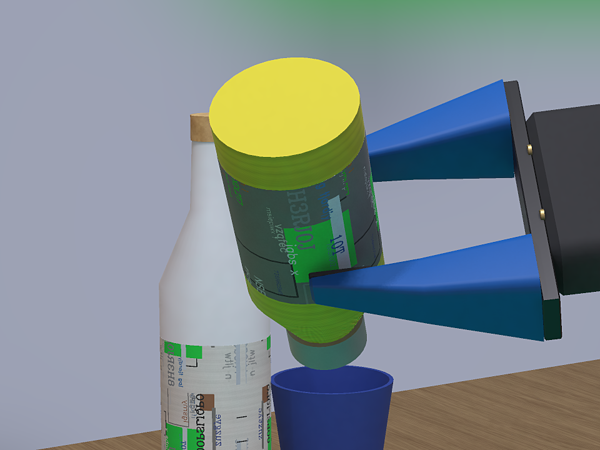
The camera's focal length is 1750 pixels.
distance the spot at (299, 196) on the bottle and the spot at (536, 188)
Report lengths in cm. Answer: 8.9 cm
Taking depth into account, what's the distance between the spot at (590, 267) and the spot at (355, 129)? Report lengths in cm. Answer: 9.3 cm
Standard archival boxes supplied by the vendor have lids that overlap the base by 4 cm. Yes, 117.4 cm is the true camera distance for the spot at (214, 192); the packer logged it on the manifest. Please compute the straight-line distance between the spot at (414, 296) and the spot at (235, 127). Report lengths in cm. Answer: 8.3 cm
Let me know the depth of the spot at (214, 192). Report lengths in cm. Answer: 117.4 cm
